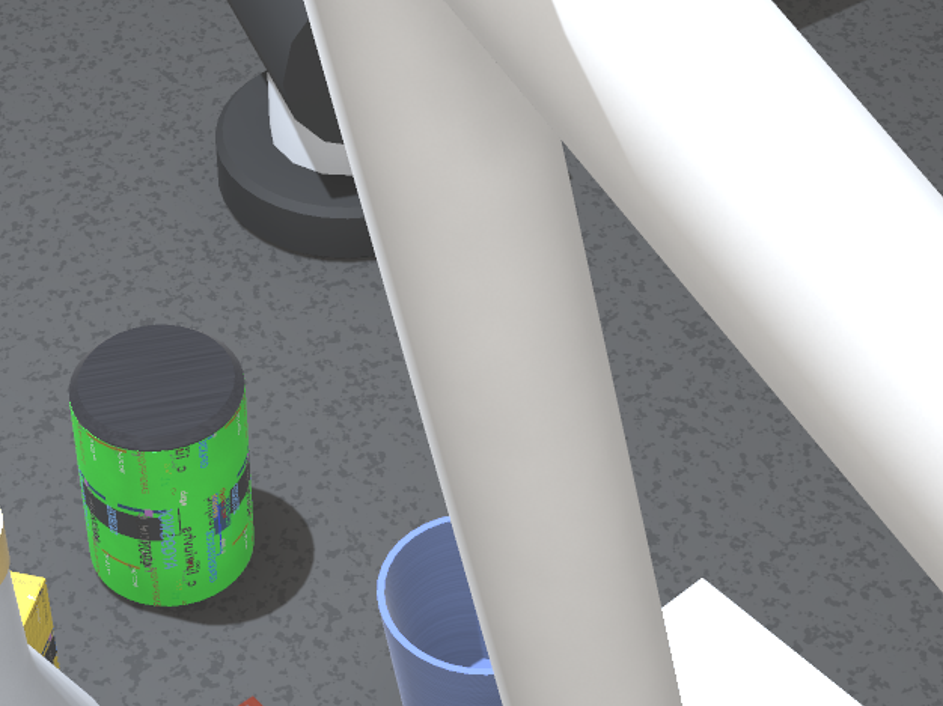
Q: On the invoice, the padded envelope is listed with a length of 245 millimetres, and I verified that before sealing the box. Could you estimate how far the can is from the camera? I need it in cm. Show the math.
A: True size ≈ 12.6 cm
Edges: (152, 325), (171, 607)
Apparent size = √((171 − 152)² + (607 − 325)²) = 283 px
Focal length ≈ 2190 px
Depth = focal length × true size ÷ apparent size = 2190 × 12.6 ÷ 283 = 97.5 cm
